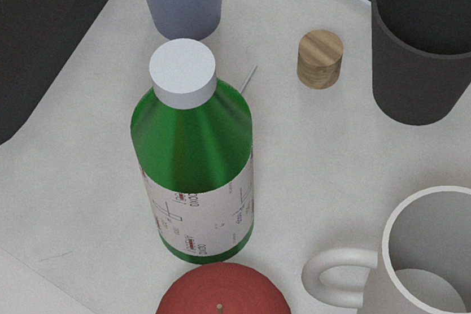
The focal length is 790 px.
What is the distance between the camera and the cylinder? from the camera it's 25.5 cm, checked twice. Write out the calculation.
Depth ≈ 25.5 cm, as given
There's nothing to calculate: the depth is 25.5 cm.
